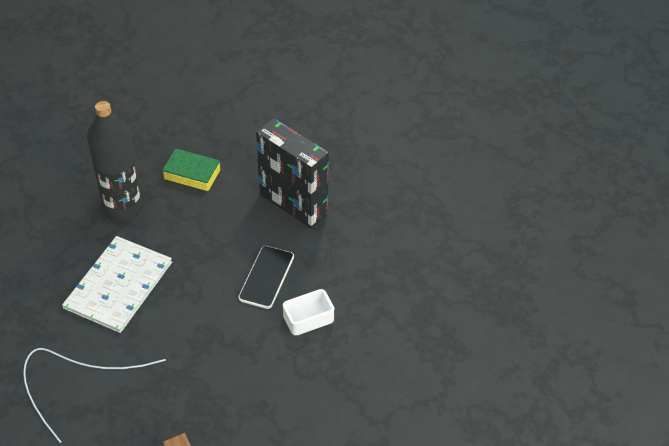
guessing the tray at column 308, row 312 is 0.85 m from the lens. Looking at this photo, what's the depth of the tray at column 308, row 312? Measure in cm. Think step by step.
Actual size ≈ 10.5 cm
Edges: (285, 320), (331, 303)
Size in pixels = sqrt((331 - 285)^2 + (320 - 303)^2) = 49 px
Focal length ≈ 1110 px
Distance = focal length * actual size / size in pixels = 1110 * 10.5 / 49 = 237.9 cm
